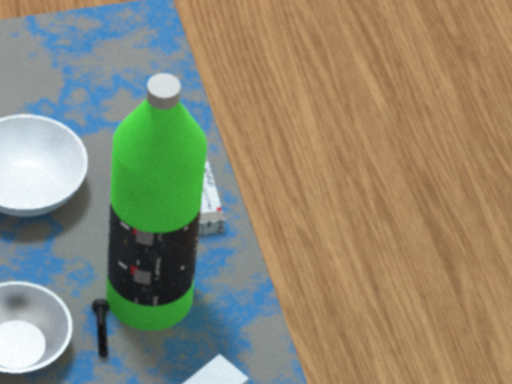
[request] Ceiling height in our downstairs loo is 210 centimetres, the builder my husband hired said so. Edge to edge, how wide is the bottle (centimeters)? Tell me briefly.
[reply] In reality, the bottle is 9 centimetres wide.
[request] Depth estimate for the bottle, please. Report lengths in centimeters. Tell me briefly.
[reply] The range from the camera to the bottle is 192 centimetres.
